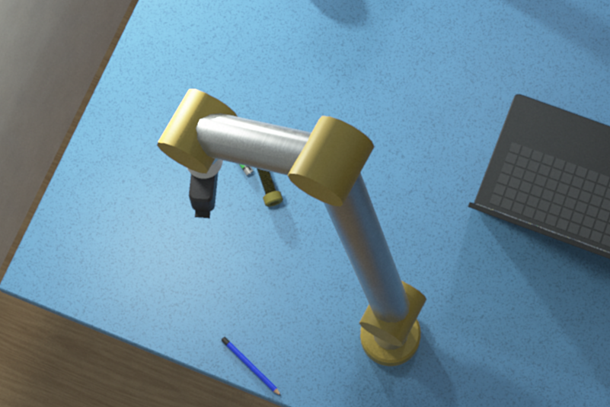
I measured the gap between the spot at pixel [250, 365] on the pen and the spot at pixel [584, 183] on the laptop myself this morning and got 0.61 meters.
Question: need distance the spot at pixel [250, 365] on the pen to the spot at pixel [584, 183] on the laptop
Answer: 0.61 meters

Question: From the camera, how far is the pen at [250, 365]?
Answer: ~2.59 meters

